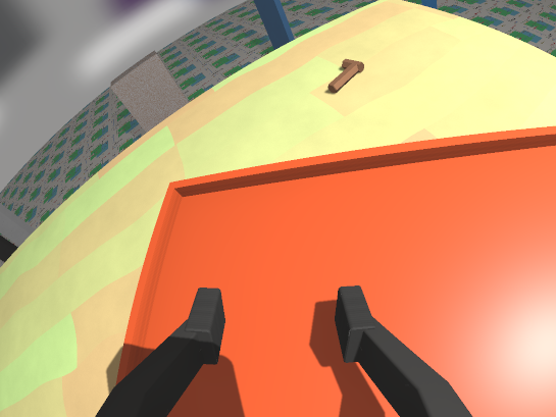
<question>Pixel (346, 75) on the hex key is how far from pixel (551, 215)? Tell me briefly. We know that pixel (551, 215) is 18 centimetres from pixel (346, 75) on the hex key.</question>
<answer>18 centimetres</answer>
